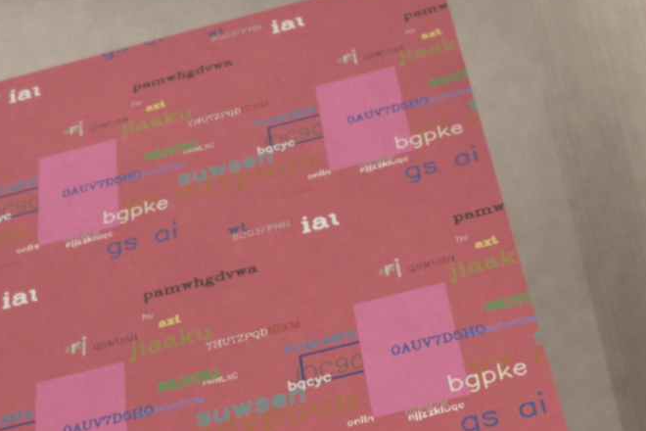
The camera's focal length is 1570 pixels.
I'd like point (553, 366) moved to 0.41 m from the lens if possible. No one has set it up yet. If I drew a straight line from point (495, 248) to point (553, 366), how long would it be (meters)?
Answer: 0.099 m
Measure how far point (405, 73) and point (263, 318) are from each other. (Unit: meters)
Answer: 0.065 m
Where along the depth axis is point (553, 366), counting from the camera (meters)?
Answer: 0.372 m
